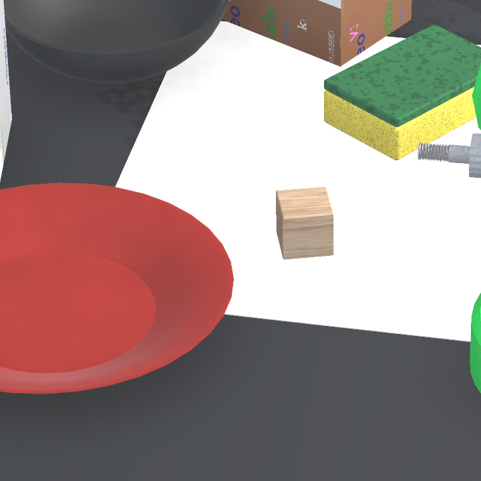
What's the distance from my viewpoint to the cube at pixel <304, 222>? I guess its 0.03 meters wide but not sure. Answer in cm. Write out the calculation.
Real size ≈ 3.0 cm
Edge pixels: (276, 225), (333, 220)
Apparent size = √((333 - 276)² + (225 - 220)²) = 57 px
Focal length ≈ 2830 px
Distance from the camera = focal length · real size / apparent size = 2830 · 3.0 / 57 = 148.9 cm
